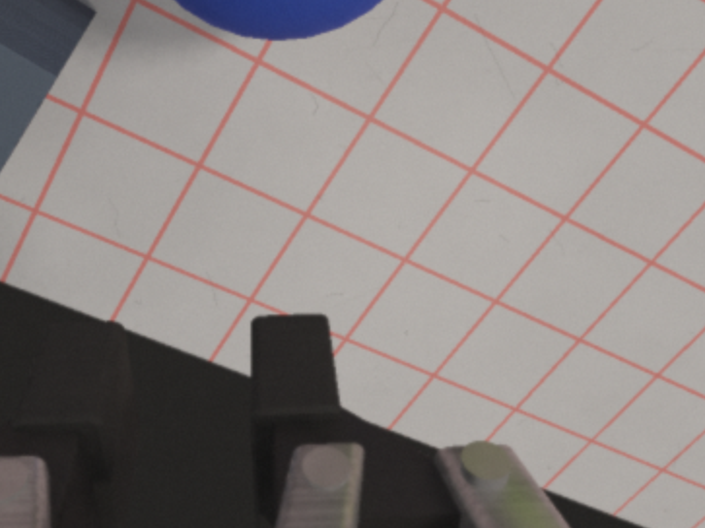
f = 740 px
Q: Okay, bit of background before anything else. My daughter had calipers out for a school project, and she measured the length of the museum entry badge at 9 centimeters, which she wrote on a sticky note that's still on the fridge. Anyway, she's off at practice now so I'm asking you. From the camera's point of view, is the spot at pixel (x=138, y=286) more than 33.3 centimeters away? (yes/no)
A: No.
